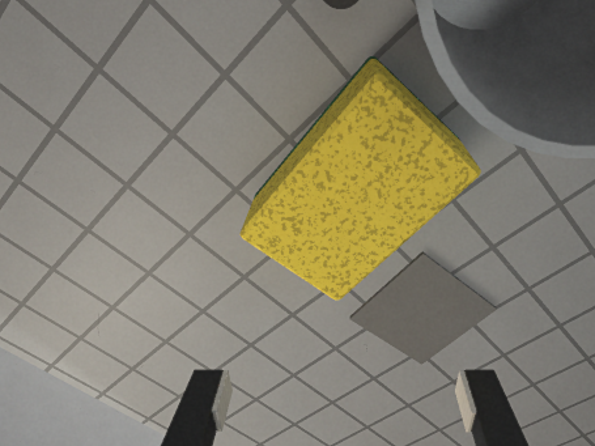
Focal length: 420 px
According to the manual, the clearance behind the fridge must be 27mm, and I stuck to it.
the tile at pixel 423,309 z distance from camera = 249mm.
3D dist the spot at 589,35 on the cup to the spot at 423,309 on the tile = 163mm.
